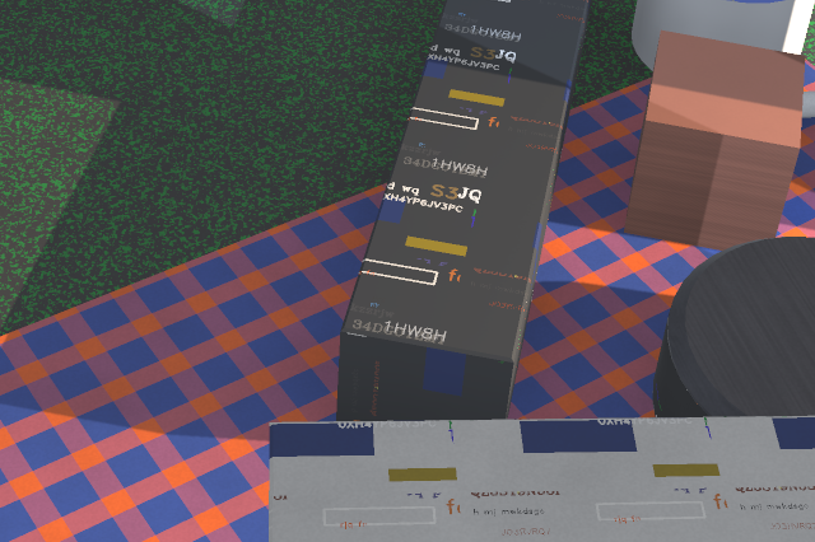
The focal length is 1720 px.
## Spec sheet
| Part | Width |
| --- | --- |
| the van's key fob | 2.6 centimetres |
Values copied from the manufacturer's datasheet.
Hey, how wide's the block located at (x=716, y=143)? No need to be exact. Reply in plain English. My estimate is 5 centimetres.
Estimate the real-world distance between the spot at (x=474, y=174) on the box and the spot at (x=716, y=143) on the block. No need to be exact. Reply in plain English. The distance is about 7 centimetres.
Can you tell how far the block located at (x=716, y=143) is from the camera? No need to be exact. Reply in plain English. 50 centimetres, roughly.
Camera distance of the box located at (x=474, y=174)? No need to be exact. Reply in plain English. The depth is 49 centimetres.
